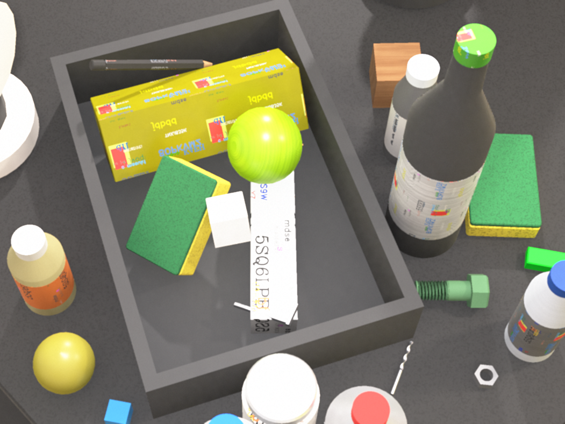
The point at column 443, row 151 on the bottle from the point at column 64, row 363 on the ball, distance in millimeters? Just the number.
384
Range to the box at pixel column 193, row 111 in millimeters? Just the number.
1014
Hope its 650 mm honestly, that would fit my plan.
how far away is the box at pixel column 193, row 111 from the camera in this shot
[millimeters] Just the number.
1014
